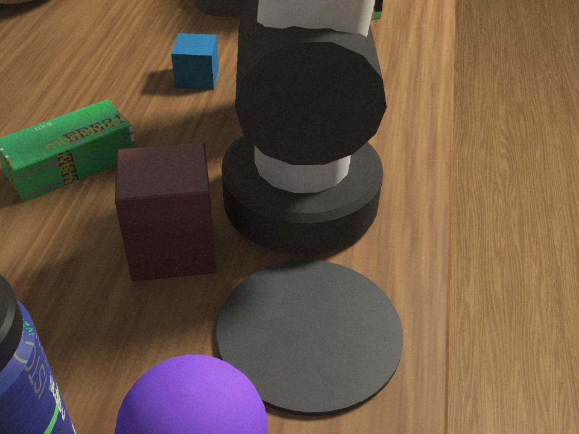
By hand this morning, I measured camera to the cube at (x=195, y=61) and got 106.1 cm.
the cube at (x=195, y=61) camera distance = 106.1 cm
